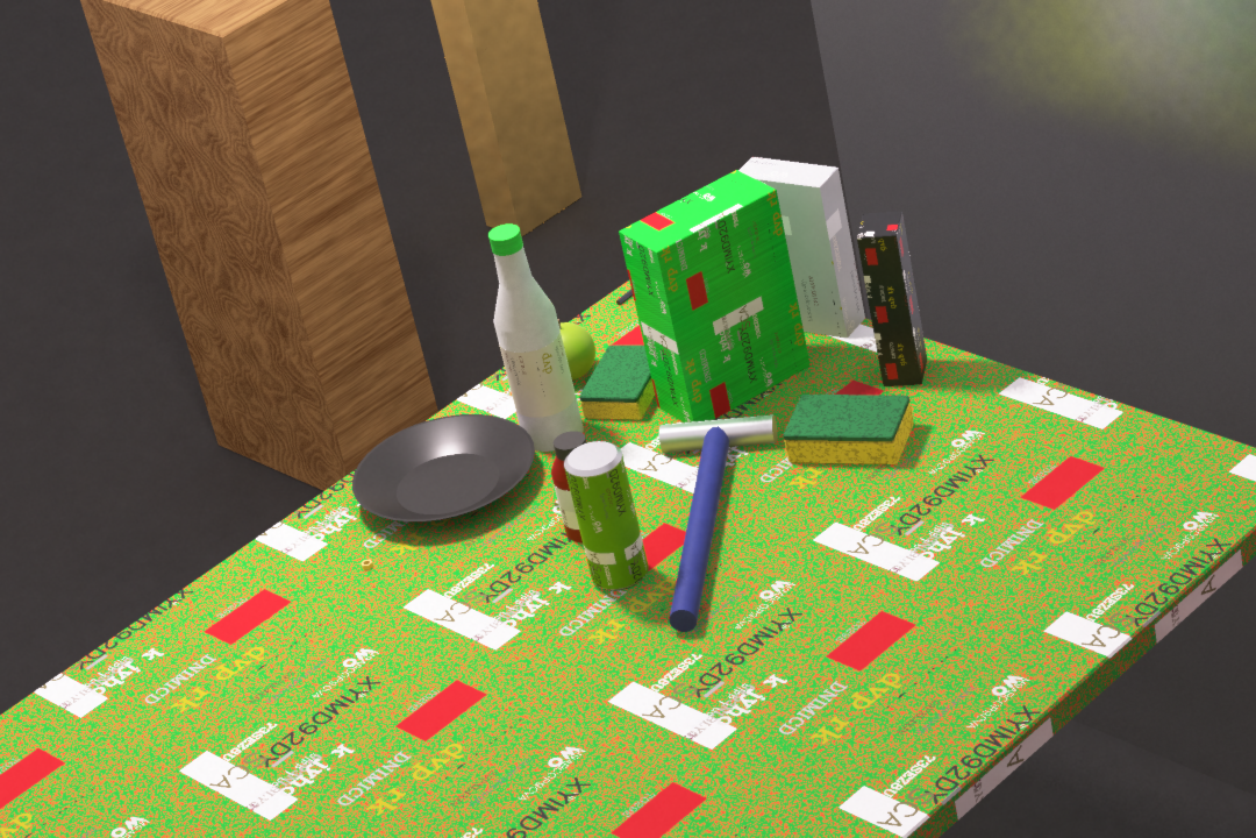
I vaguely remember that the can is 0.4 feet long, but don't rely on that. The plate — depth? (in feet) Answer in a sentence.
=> The plate sits about 10.7 feet away.
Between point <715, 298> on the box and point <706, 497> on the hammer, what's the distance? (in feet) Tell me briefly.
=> ~0.7 feet
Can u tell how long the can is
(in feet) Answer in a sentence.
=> I make the can about 0.5 feet.
